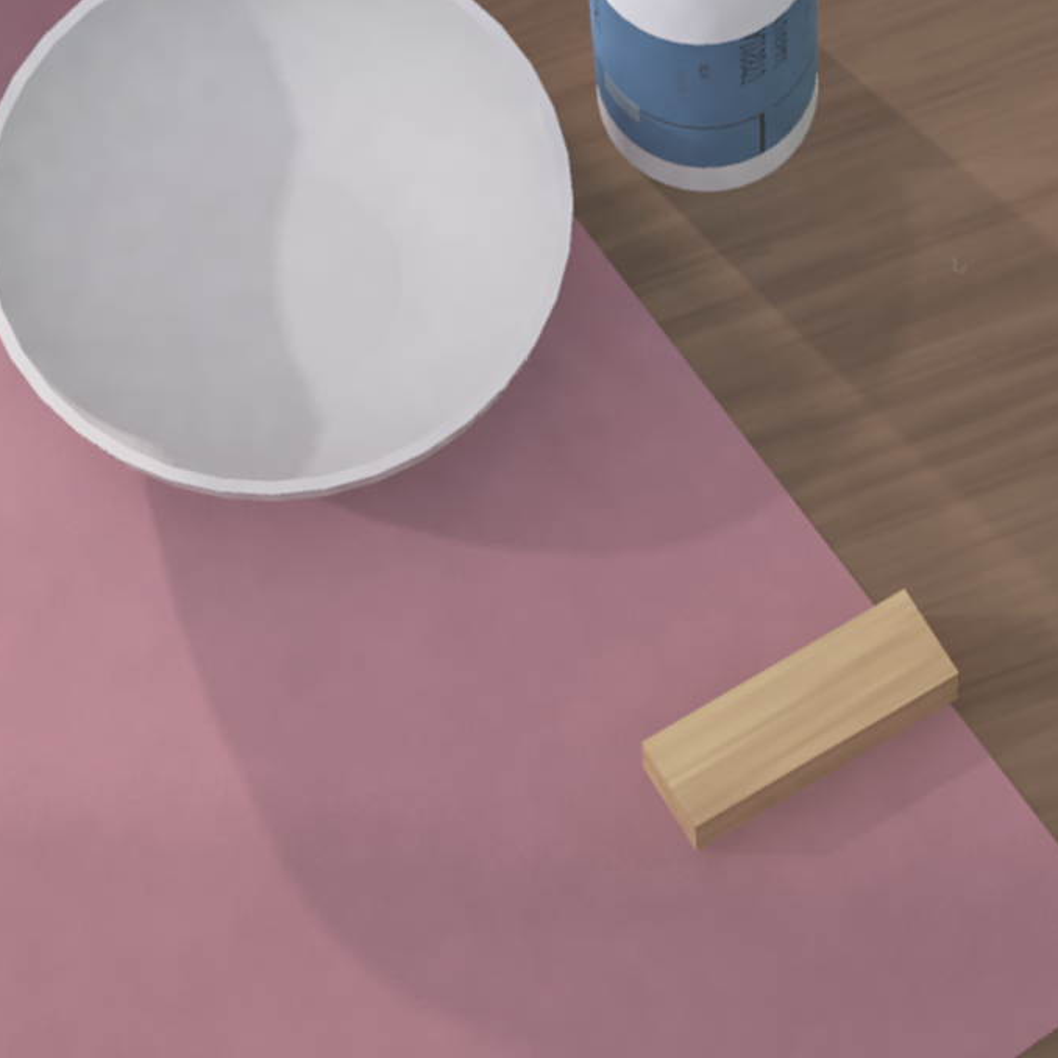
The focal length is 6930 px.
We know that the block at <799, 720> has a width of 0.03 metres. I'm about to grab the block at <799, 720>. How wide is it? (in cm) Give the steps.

Real size = 3.0 cm (your figure)
There's nothing to calculate: the width is 3.0 cm.
